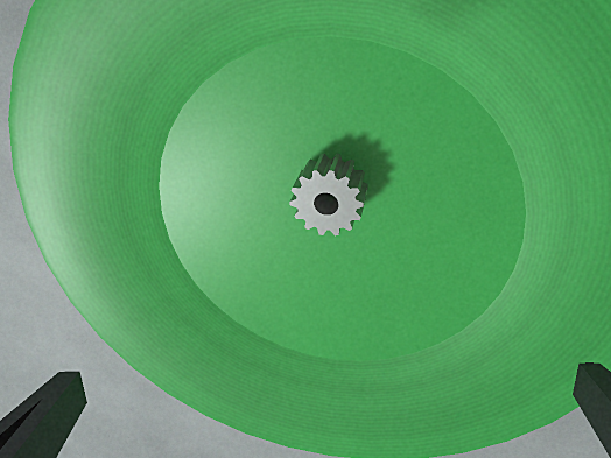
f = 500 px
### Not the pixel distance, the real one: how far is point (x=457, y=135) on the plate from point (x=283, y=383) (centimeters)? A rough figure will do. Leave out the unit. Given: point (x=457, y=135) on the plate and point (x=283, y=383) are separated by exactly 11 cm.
11

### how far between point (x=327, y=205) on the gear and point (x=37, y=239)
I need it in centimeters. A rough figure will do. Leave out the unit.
10

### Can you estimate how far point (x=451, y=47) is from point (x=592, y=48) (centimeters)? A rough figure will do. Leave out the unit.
3

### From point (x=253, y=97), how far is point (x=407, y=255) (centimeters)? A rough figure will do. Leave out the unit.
6

